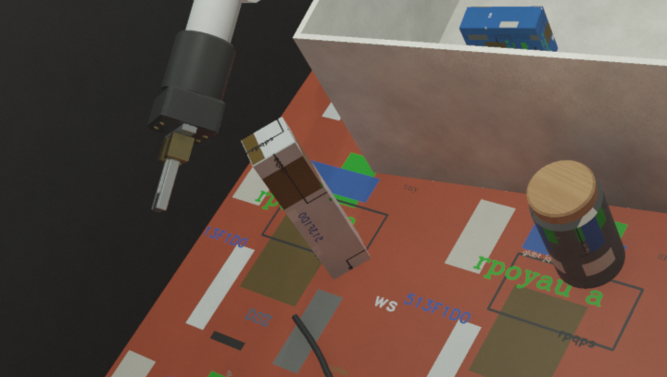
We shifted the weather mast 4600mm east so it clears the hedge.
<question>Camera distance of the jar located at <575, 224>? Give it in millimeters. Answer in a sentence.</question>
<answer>The range from the camera to the jar located at <575, 224> is 1058mm.</answer>
